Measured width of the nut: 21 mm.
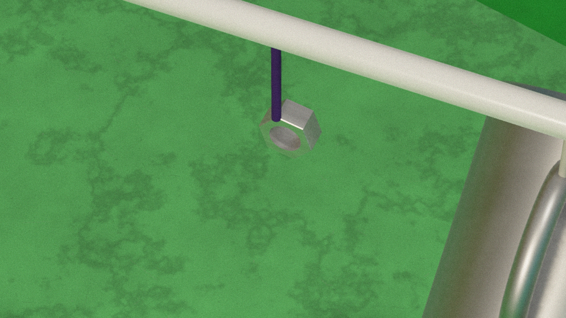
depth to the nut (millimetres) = 724
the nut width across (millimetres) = 21
